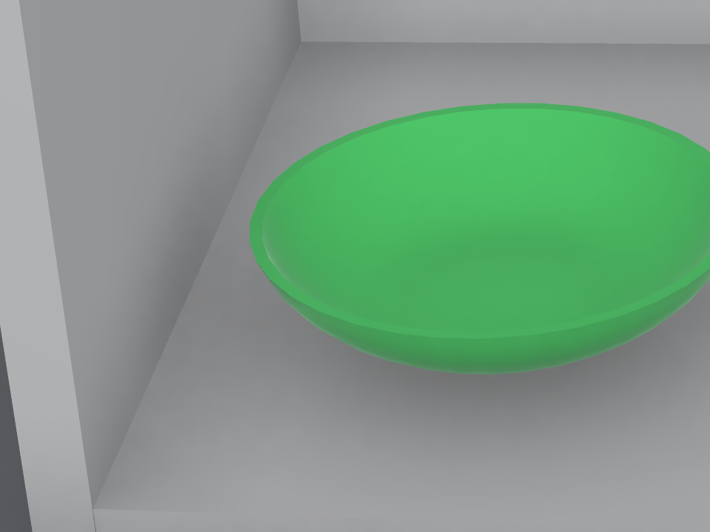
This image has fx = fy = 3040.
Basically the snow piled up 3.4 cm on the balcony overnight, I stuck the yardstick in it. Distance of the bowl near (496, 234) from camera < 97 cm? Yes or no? yes
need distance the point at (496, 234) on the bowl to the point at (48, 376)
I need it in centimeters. about 14.5 cm
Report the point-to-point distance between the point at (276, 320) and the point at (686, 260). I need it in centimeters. about 9.8 cm
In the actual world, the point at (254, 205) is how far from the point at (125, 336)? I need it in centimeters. about 10.2 cm
